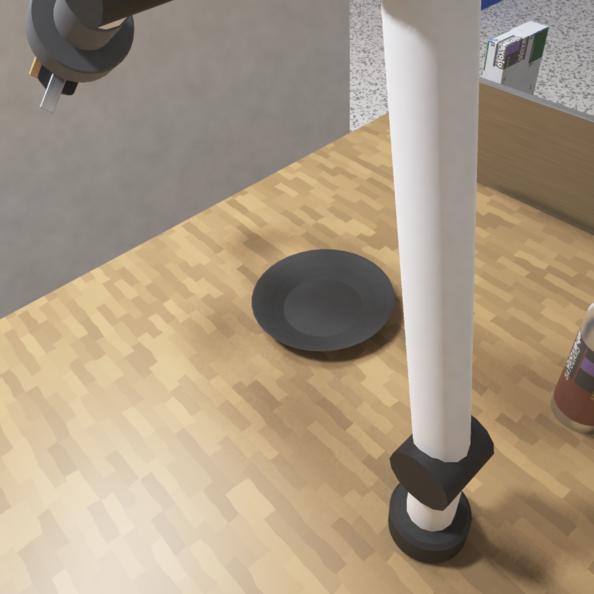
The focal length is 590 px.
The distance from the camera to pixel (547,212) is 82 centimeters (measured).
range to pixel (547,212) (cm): 82
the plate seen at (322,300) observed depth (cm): 72.7
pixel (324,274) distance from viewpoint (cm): 75.6
